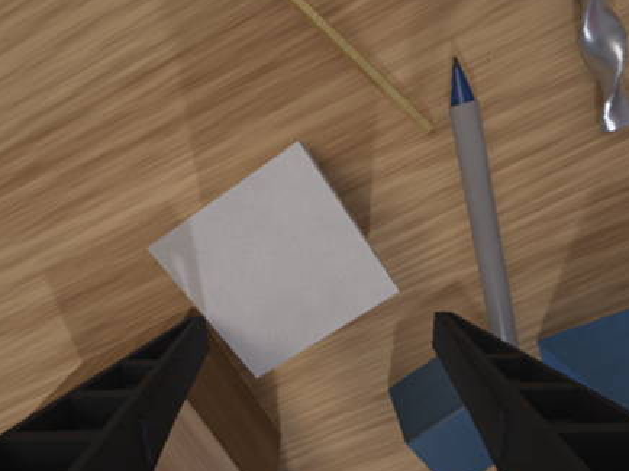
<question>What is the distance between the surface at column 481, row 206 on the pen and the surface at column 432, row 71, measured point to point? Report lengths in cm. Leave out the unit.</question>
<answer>5.2</answer>
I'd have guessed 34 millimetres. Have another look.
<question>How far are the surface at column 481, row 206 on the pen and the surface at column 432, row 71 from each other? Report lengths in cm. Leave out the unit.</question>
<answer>5.2</answer>
